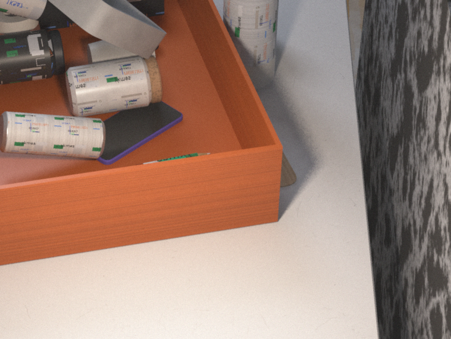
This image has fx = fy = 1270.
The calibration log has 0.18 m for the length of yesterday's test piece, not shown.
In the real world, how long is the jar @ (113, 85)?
0.13 m
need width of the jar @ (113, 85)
0.07 m
